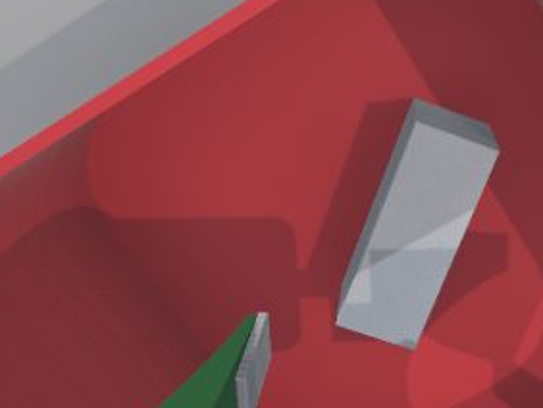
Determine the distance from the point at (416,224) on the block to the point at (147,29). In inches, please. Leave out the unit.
3.7
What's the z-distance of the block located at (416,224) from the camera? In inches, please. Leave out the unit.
8.1
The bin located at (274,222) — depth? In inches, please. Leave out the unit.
9.5
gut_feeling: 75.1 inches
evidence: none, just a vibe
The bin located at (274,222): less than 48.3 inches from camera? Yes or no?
Yes
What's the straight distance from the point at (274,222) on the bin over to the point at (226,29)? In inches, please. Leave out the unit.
4.3
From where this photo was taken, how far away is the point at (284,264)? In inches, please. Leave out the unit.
9.7
